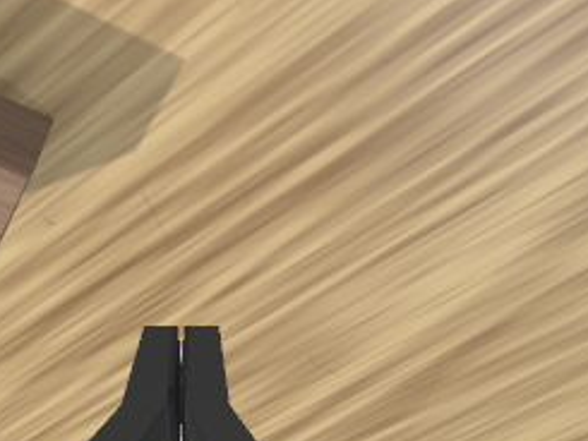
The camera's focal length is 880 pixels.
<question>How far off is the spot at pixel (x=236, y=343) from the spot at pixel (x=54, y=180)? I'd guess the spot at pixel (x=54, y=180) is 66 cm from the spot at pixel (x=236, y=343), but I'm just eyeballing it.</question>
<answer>9 cm</answer>
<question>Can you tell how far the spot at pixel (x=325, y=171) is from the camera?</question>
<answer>27.2 cm</answer>
